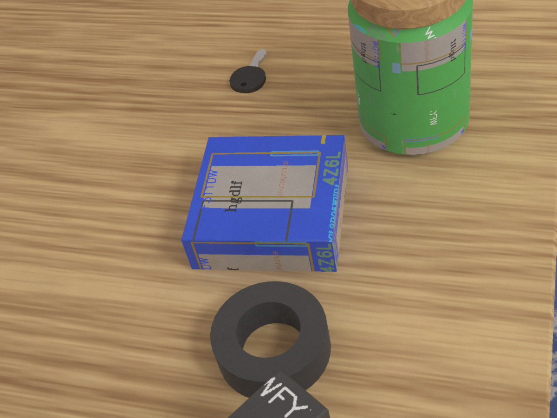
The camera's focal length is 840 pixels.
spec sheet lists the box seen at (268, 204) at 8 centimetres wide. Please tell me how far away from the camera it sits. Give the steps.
Real size ≈ 8.0 cm, as given
Edge pixels: (192, 201), (343, 203)
Size in the image = √((343 - 192)² + (203 - 201)²) = 151 px
Distance = focal length × real size / size in the image = 840 × 8.0 / 151 = 44.5 cm
